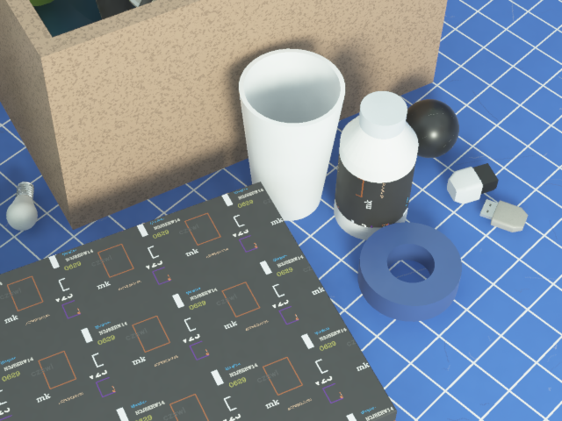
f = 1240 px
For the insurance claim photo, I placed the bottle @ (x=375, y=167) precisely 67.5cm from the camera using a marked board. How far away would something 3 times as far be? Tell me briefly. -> That comes to 202.5cm.
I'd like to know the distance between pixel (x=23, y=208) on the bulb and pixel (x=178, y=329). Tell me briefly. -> 13.9cm
